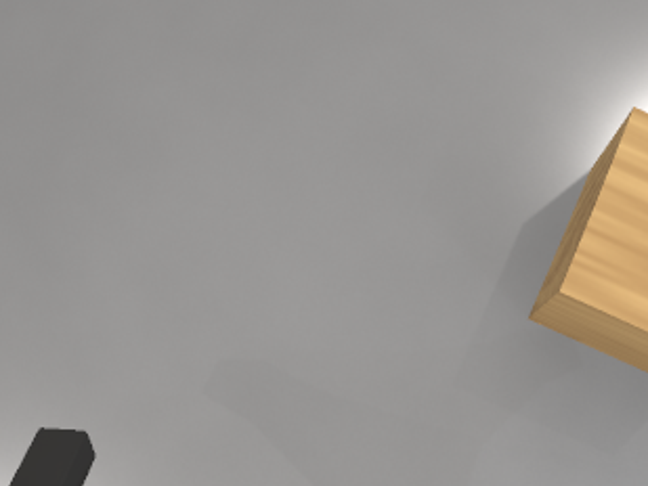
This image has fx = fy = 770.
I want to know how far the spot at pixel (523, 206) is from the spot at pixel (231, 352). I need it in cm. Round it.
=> 7
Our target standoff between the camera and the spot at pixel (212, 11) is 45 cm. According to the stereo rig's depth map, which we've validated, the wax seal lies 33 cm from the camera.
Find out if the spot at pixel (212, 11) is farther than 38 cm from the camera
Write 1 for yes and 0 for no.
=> 0
